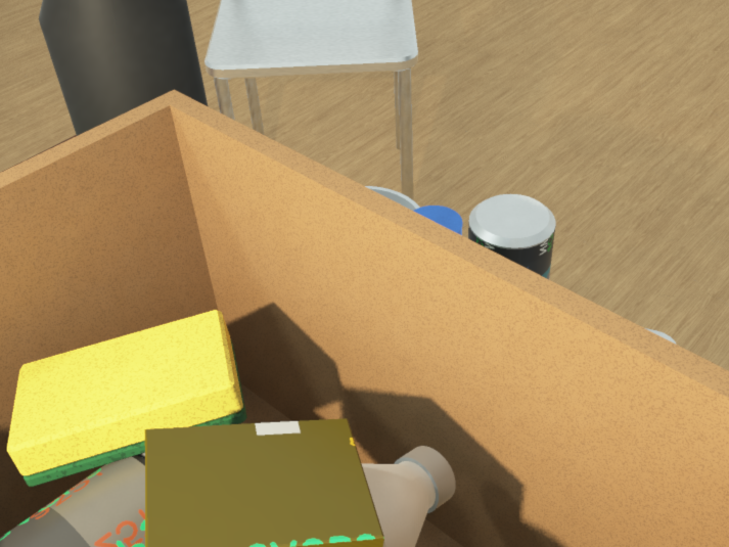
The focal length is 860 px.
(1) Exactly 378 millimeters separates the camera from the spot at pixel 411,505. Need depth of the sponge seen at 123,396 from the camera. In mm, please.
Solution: 403
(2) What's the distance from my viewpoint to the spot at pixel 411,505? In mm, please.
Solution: 378
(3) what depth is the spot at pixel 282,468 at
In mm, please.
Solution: 334
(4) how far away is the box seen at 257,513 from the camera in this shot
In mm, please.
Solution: 312
